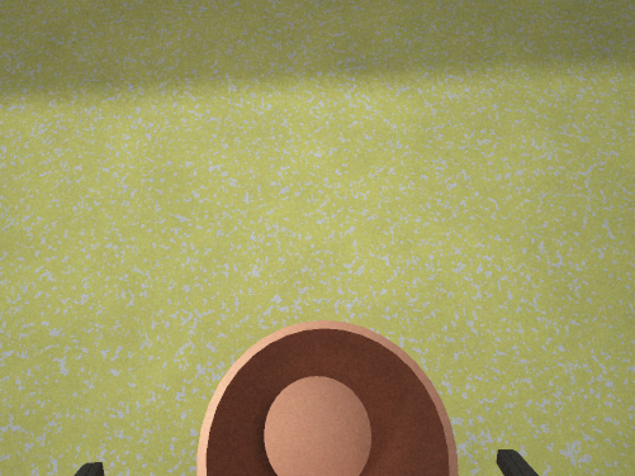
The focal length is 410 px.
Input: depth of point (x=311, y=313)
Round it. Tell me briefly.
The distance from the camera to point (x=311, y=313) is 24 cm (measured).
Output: Based on your figure, 24 cm.
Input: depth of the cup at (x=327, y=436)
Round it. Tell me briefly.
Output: 21 cm.
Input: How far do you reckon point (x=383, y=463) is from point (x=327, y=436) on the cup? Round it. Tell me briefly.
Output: I get 3 cm.
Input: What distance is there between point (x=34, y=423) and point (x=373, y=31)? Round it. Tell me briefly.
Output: 35 cm
